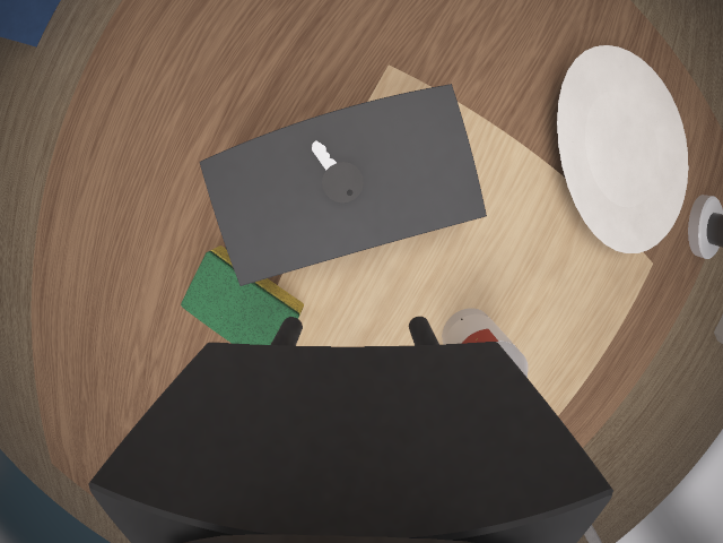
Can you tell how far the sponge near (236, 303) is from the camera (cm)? 25.8 centimetres.
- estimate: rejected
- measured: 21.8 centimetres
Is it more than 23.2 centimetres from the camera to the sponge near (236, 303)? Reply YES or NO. NO.
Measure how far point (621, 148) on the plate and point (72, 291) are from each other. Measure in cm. 56 centimetres.
